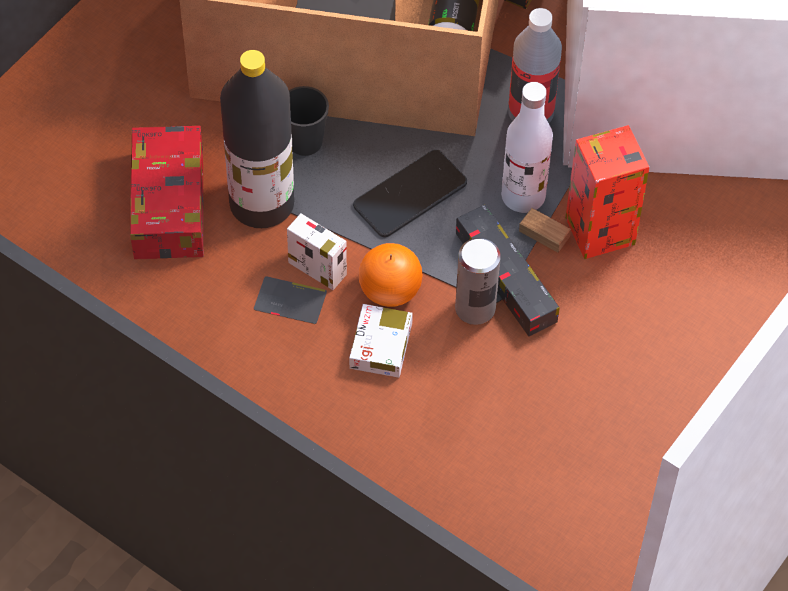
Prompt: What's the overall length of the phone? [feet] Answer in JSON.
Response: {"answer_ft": 0.5}

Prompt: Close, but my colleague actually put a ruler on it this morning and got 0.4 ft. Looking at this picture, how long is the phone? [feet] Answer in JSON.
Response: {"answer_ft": 0.4}

